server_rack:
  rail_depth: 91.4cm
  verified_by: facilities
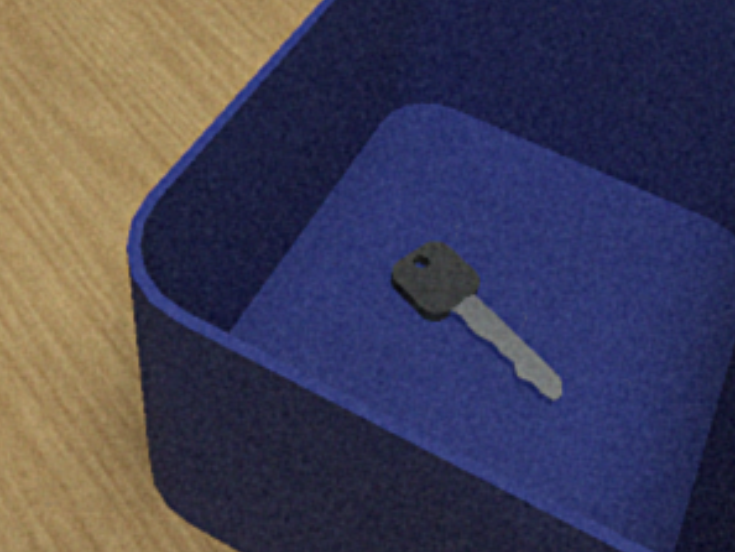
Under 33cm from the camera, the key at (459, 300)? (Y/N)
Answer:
Y.
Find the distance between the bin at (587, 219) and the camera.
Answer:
27.1cm.
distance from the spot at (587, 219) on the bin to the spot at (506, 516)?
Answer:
13.9cm.
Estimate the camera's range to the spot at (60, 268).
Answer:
24.6cm.
